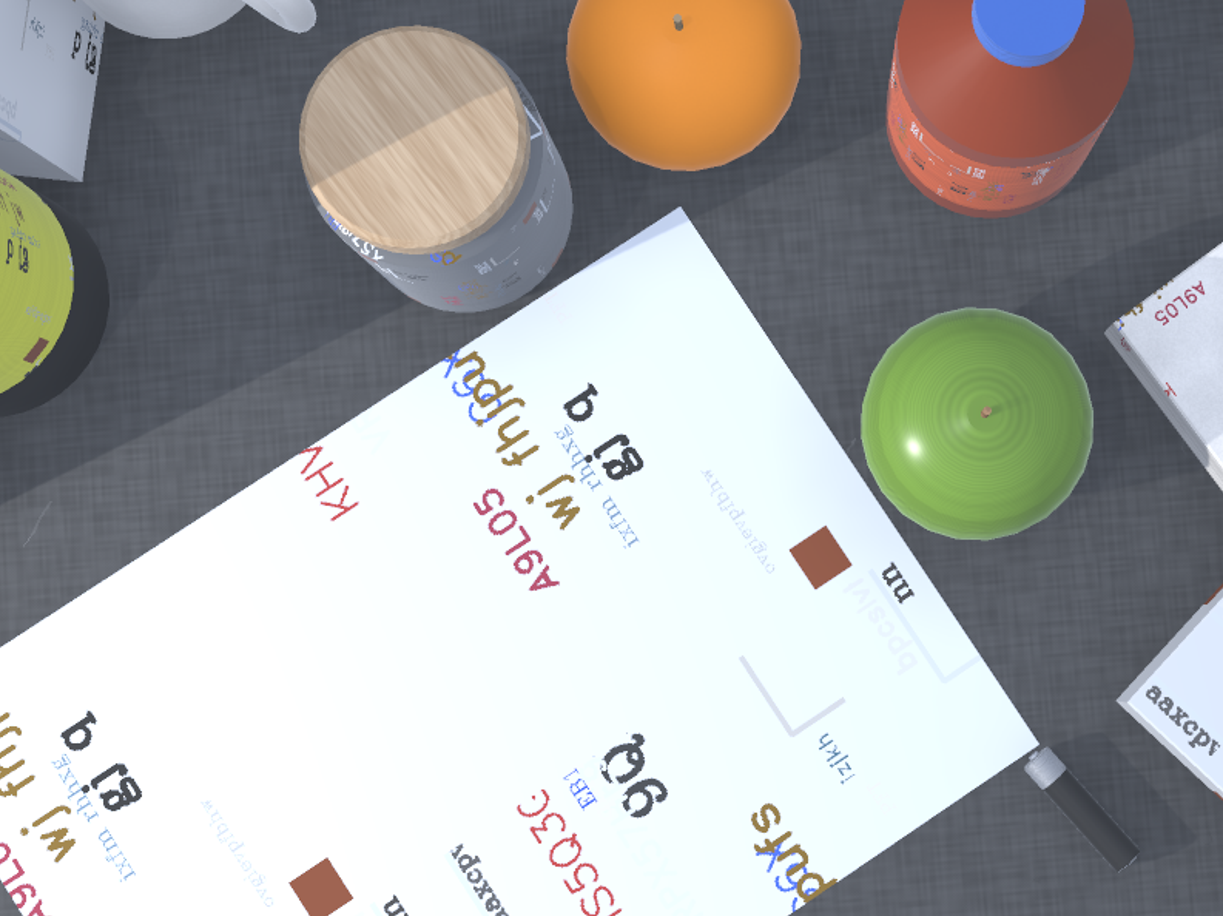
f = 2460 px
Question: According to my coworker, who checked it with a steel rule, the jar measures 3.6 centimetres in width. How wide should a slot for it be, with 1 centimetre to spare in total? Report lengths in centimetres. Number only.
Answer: 4.6

